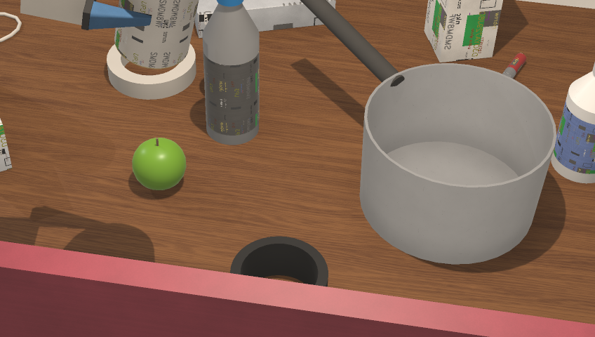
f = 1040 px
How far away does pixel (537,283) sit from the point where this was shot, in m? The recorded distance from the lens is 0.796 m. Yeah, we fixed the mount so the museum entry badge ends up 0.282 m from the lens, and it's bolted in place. 0.796 m
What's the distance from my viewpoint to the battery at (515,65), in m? 0.982 m
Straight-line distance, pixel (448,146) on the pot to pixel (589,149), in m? 0.12 m
